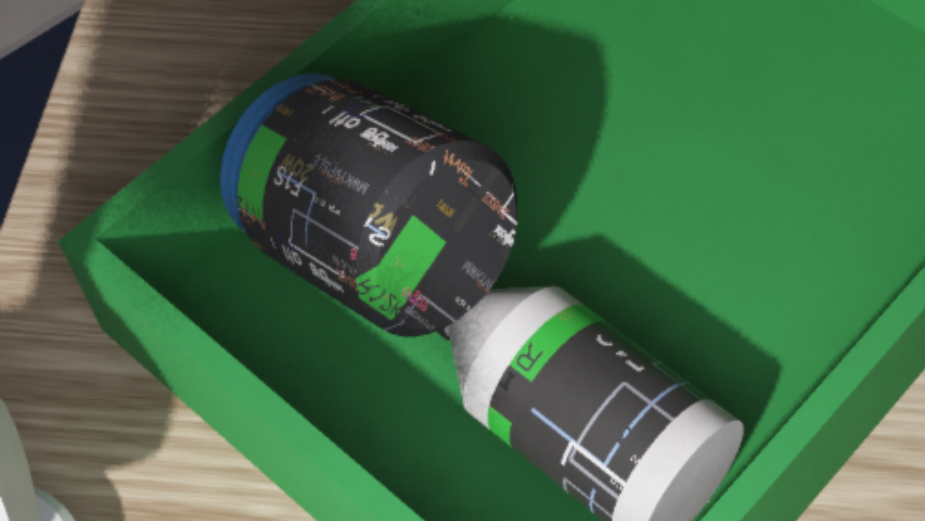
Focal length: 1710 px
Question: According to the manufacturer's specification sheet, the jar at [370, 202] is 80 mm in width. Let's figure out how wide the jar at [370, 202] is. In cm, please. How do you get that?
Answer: Actual span = 8.0 cm, as given
Answer: 8.0 cm
